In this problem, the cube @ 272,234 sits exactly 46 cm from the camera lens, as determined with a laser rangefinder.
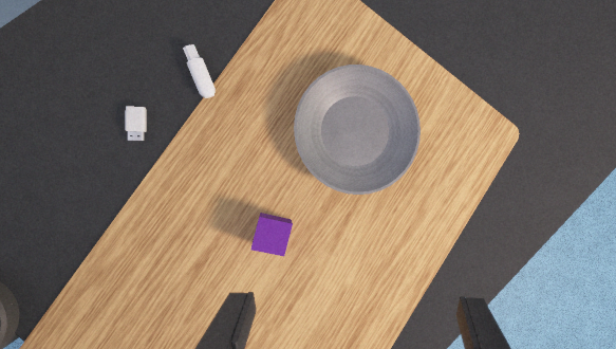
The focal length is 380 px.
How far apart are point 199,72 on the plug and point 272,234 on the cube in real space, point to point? Straight line: 20.9 cm.
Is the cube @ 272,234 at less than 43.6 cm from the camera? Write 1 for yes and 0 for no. 0
